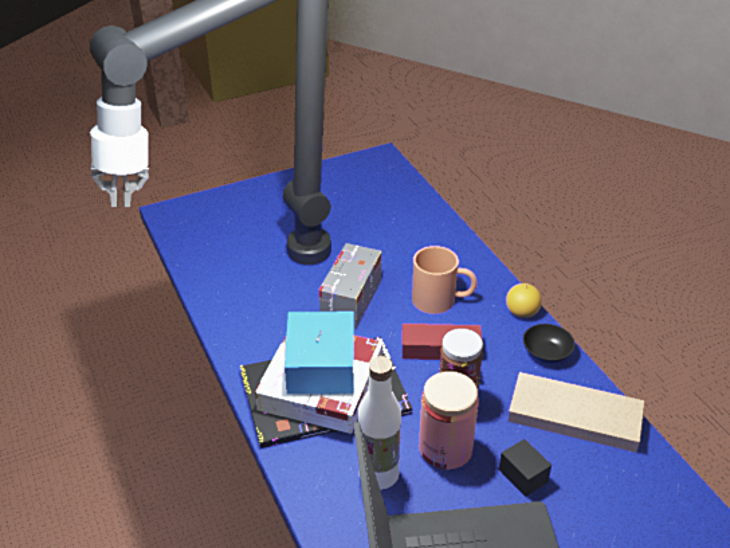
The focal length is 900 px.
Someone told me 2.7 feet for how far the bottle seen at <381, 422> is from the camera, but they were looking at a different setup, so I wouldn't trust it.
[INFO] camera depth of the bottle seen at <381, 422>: 4 feet
